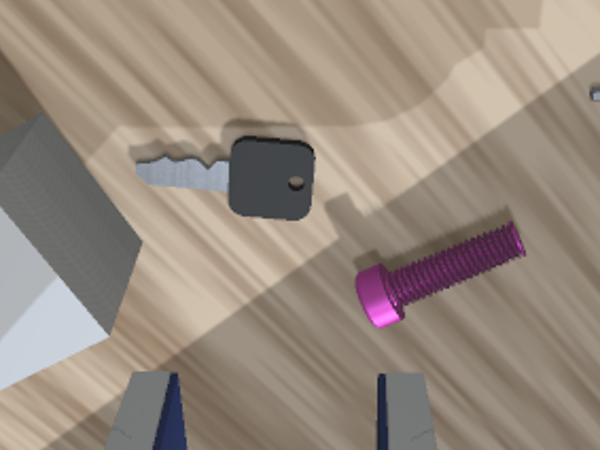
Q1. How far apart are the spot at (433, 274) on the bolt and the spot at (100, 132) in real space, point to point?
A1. 8.7 cm

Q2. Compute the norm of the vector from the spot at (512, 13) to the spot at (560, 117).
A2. 2.9 cm

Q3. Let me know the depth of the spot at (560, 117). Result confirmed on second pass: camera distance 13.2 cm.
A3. 13.2 cm

